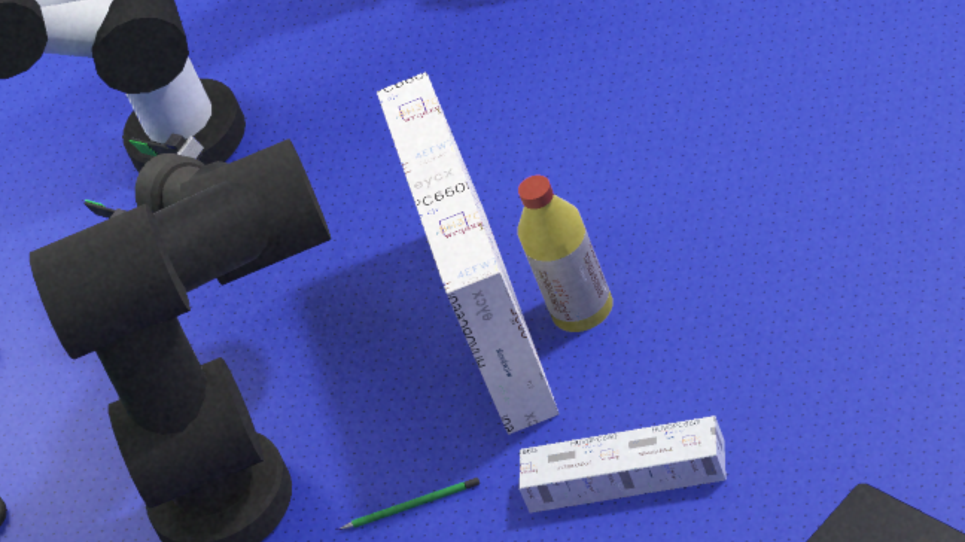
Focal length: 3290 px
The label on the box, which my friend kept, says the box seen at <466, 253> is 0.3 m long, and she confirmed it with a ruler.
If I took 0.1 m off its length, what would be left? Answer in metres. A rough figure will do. 0.2 m
